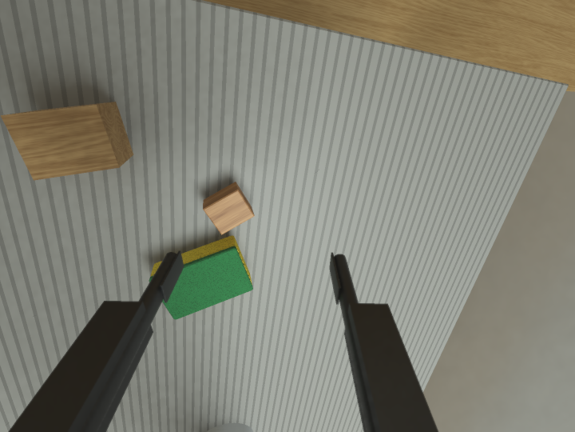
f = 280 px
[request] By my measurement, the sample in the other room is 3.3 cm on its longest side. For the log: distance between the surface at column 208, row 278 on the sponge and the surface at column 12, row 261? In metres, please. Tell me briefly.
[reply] Close to 0.172m.
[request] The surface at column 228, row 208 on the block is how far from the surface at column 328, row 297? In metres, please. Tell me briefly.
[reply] Just about 0.189m.
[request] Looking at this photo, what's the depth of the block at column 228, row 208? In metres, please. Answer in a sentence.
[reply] That's 0.256m.
